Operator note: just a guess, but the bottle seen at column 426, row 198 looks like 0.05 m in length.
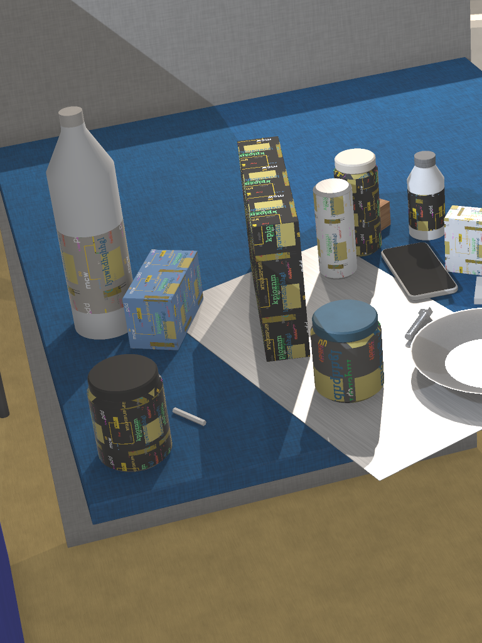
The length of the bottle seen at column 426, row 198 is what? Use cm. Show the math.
Depth ≈ 200.9 cm
Opposite edges: (425, 150), (427, 240)
Size in pixels = √((427 - 425)² + (240 - 150)²) = 90 px
Focal length ≈ 1400 px
True size = depth · size in pixels / focal length = 200.9 · 90 / 1400 = 12.9 cm
